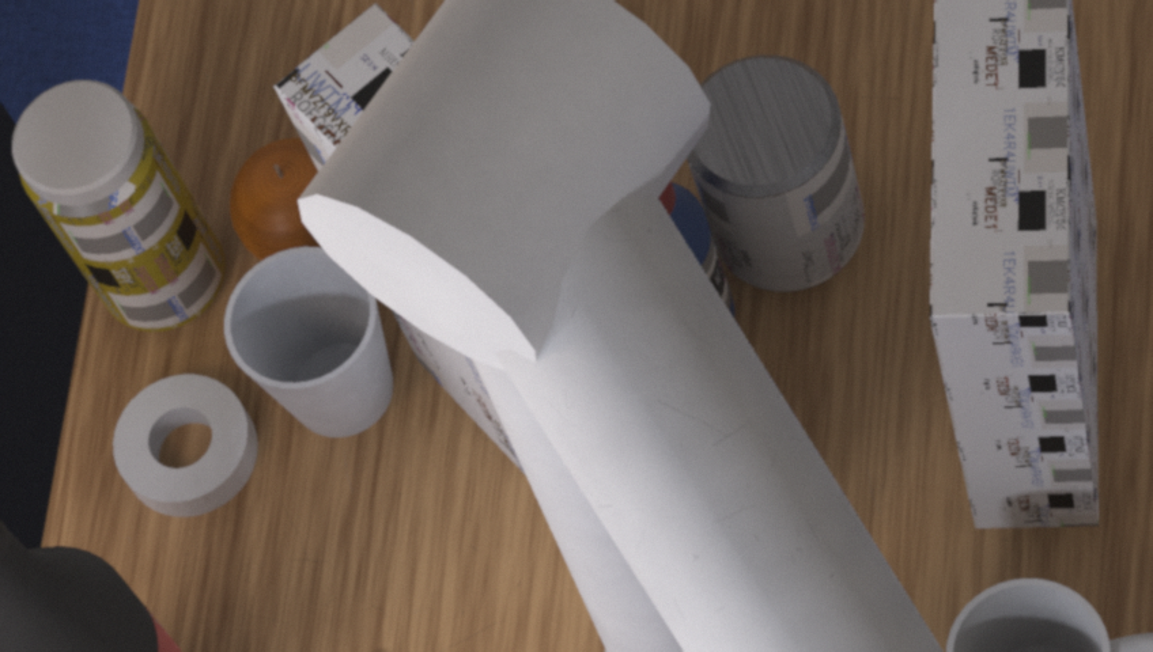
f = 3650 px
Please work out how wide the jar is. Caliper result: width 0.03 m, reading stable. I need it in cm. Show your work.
Actual span = 3.0 cm (your figure)
So the width is 3.0 cm.
